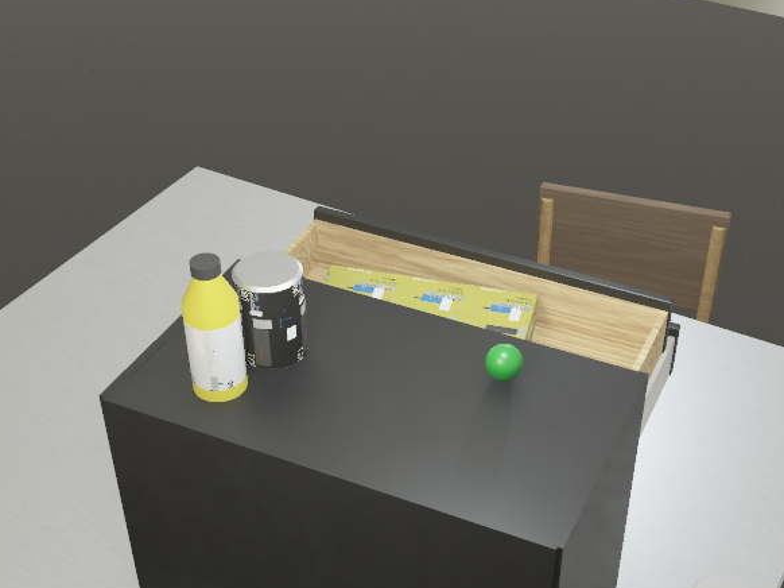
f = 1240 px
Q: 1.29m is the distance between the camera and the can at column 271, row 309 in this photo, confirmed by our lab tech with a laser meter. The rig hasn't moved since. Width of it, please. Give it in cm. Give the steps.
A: Depth ≈ 129.0 cm, as given
Opposite edges: (240, 313), (304, 307)
Size in the image = √((304 - 240)² + (313 - 307)²) = 64 px
Physical size = depth × size in the image / focal length = 129.0 × 64 / 1240 = 6.7 cm
